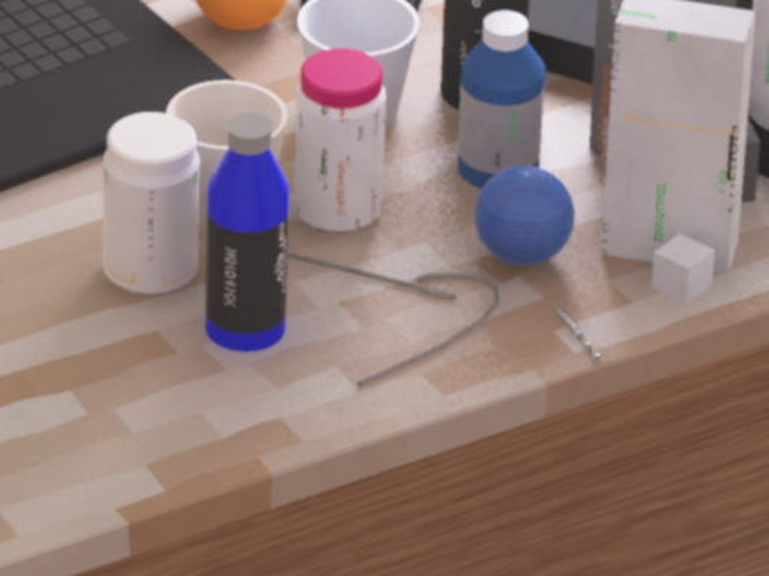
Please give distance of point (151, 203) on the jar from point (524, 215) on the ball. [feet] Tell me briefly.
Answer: Looks like 0.8 ft.
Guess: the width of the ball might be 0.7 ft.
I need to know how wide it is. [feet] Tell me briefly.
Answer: Just about 0.2 ft.
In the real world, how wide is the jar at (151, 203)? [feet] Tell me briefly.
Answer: Looks like 0.2 ft.
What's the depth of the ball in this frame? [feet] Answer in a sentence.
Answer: It's about 13.6 ft away.
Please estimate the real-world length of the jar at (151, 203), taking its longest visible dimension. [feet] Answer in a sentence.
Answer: I'd put the jar at (151, 203) at 0.4 ft.
